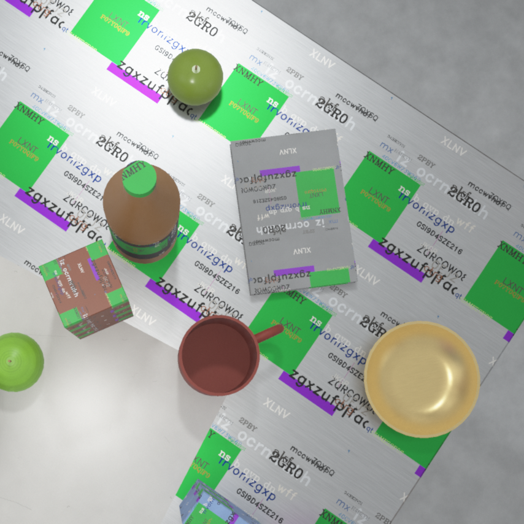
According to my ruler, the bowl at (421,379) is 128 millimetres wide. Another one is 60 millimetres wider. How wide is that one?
188 millimetres
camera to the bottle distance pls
1004 millimetres
